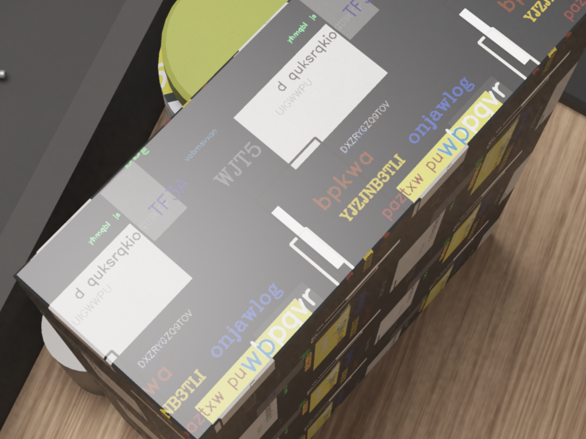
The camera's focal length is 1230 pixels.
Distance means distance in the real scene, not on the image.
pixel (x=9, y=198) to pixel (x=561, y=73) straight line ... 27.5 centimeters
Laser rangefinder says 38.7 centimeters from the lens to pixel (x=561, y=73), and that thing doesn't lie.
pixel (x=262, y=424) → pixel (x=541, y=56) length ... 14 centimeters
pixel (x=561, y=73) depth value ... 38.7 centimeters
